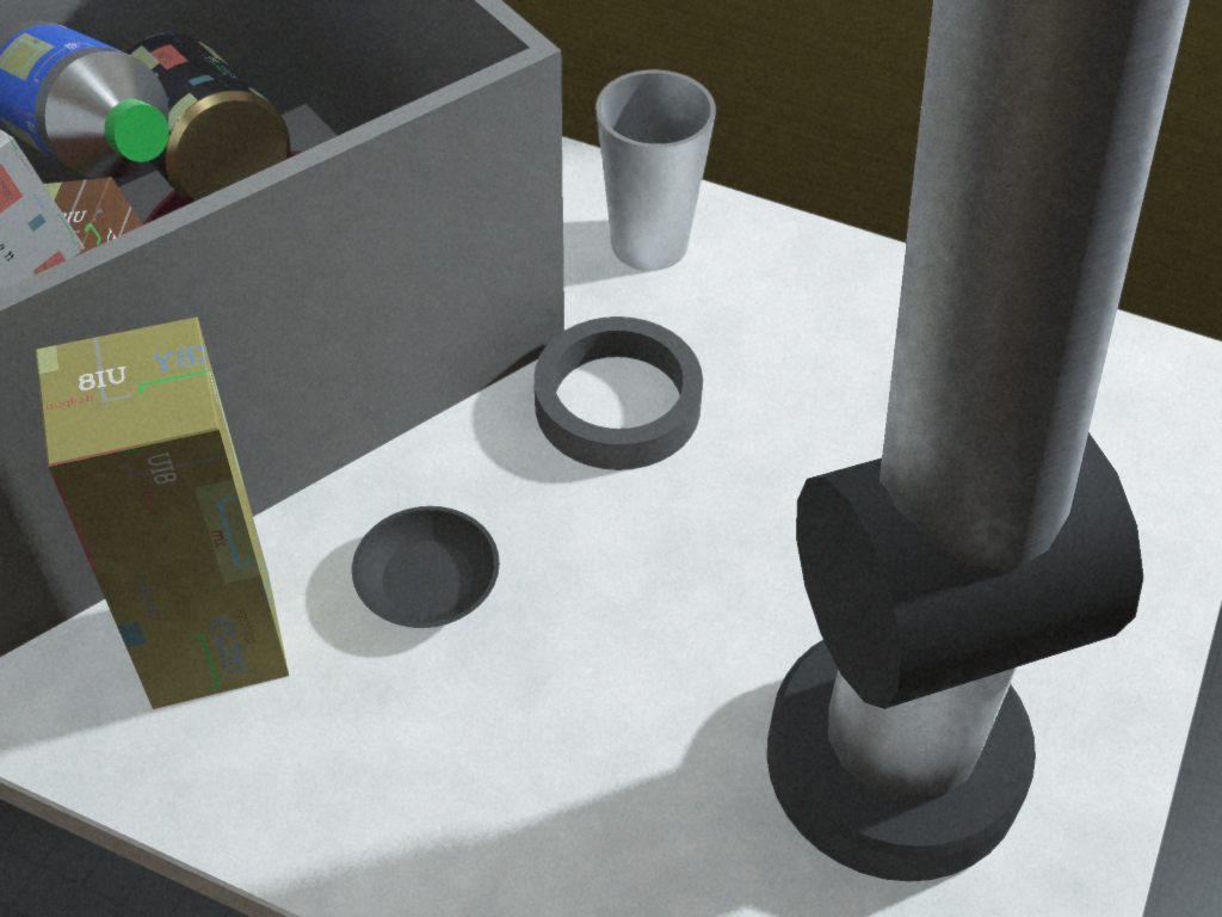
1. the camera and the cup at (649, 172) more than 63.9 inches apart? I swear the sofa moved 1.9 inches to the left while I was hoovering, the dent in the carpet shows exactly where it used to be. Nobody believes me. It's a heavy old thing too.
no
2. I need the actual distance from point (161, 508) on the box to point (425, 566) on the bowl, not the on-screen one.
7.9 inches
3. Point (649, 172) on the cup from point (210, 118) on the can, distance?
10 inches
